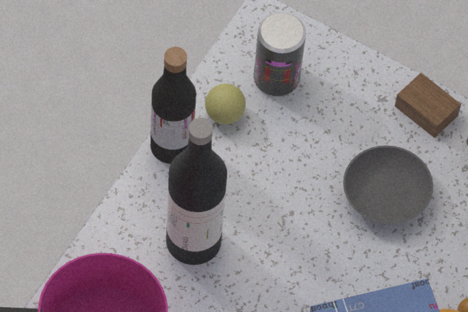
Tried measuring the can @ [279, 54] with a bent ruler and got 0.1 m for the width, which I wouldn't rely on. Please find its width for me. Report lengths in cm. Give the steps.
Depth ~ 321.7 cm
Edges: (256, 52), (302, 56)
Apparent size = sqrt((302 - 256)**2 + (56 - 52)**2) = 46 px
Focal length ~ 2340 px
Real size = depth * apparent size / focal length = 321.7 * 46 / 2340 = 6.3 cm
